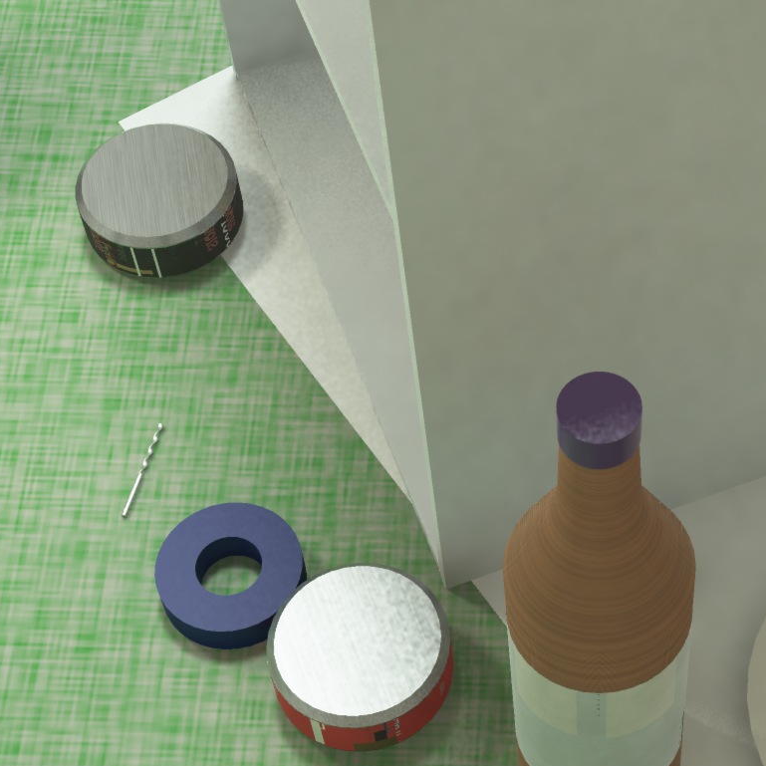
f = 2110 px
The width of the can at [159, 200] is 8.3 cm.
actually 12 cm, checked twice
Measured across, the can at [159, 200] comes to 12 cm.
